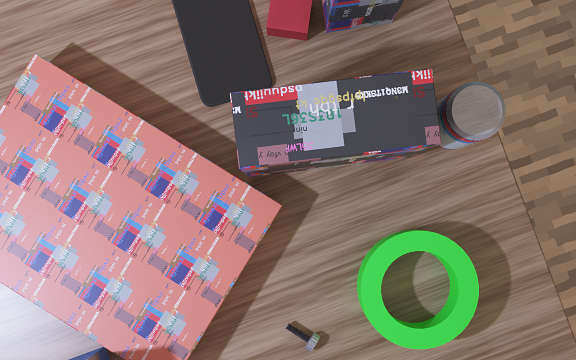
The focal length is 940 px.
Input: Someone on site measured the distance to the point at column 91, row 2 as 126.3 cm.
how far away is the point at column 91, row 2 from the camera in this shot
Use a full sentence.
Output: The depth of the point at column 91, row 2 is 126.3 cm.
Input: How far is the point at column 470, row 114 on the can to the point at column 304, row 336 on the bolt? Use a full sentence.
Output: Measured in 3D, the distance from the point at column 470, row 114 on the can to the point at column 304, row 336 on the bolt is 37 cm.
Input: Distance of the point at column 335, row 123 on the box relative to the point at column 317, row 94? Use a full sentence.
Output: The distance from the point at column 335, row 123 on the box to the point at column 317, row 94 is 3.6 cm.
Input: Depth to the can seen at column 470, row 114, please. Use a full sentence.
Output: The camera is separated from the can seen at column 470, row 114 by 108.4 cm.
